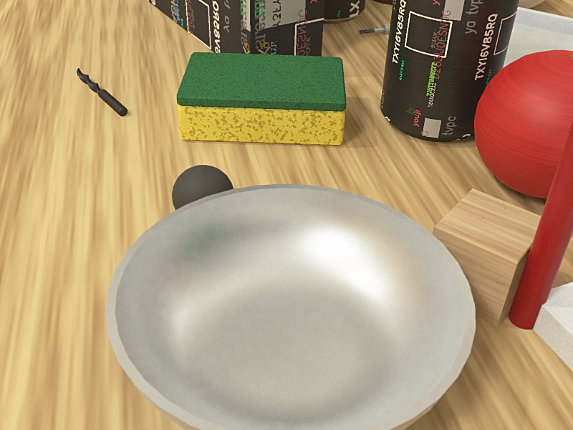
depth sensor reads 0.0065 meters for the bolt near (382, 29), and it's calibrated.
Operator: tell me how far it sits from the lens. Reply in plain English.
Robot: Roughly 0.477 meters. The 0.0065 meters figure must have the wrong number or unit.
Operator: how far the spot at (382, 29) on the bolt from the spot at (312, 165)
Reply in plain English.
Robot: Somewhere around 0.189 meters.
